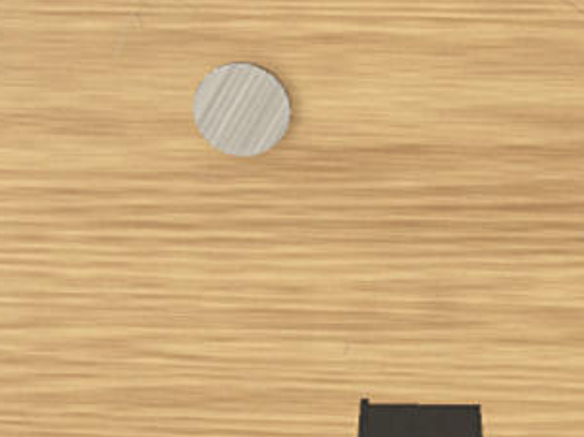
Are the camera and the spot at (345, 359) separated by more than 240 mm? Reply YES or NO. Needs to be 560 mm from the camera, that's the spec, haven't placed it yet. YES
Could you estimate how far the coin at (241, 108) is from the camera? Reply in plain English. 319 mm, roughly.
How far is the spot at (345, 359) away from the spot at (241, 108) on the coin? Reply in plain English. About 79 mm apart.
